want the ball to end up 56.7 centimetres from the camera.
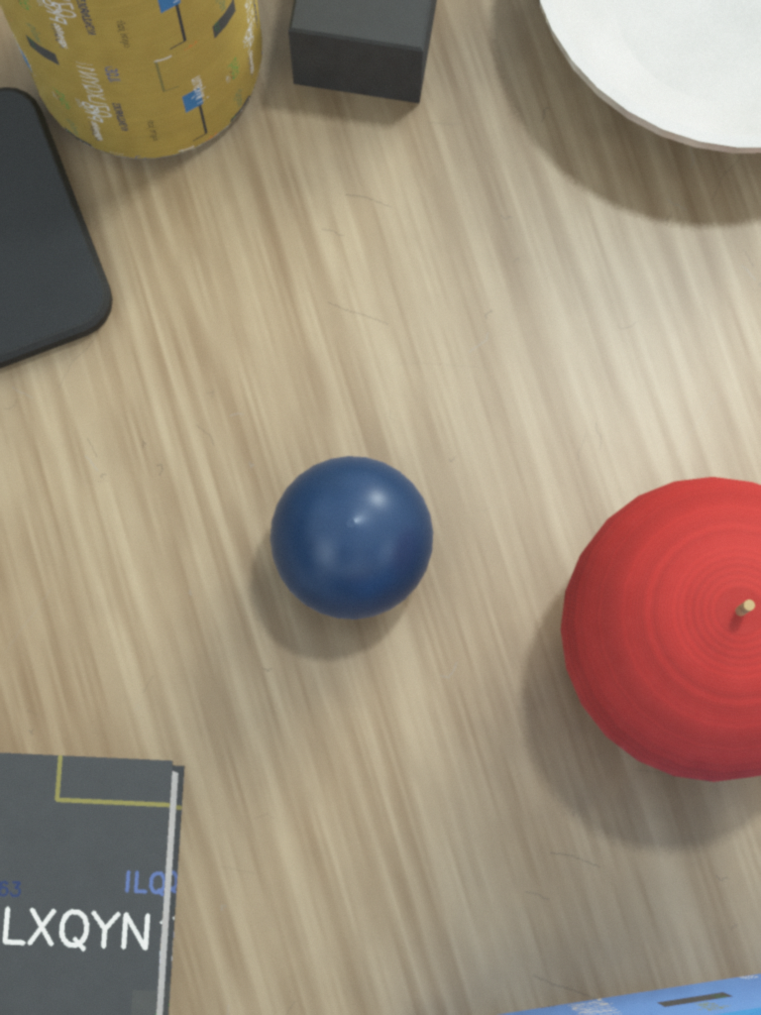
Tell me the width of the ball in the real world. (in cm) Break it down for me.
Distance ≈ 47.8 cm
Edge pixels: (271, 537), (432, 537)
Span in pixels = 432 − 271 = 161 px
Focal length ≈ 1860 px
Real span = distance × span in pixels ÷ focal length = 47.8 × 161 ÷ 1860 = 4.1 cm
